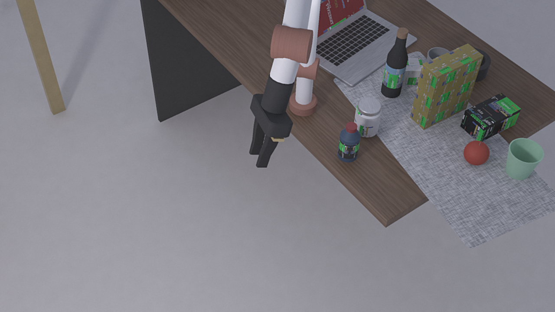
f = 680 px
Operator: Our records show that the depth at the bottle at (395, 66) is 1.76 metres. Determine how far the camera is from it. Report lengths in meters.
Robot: 1.76 metres
